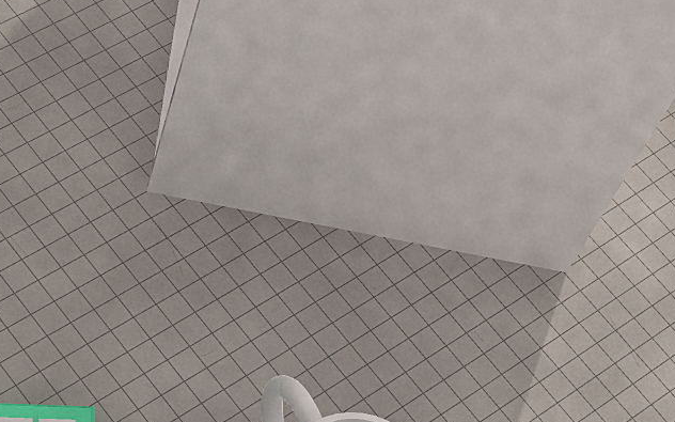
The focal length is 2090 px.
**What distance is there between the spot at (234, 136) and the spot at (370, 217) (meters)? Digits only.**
0.09

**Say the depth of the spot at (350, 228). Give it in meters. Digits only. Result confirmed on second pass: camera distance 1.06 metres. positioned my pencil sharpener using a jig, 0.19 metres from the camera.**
1.06

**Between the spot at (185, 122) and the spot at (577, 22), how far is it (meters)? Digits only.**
0.2

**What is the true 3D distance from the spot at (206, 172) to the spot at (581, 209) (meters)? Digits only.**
0.19

